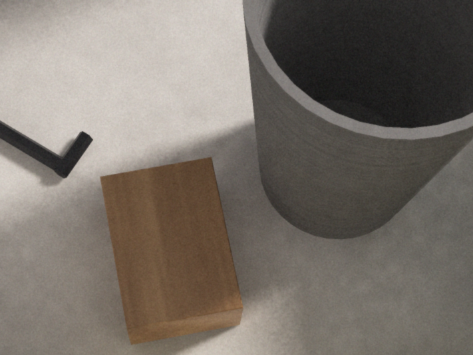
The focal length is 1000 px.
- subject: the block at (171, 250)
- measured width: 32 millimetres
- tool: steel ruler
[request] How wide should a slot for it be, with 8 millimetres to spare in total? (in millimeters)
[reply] 40 millimetres.
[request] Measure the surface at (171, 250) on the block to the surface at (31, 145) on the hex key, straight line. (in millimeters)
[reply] 60 millimetres.
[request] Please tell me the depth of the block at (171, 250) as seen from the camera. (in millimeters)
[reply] 279 millimetres.
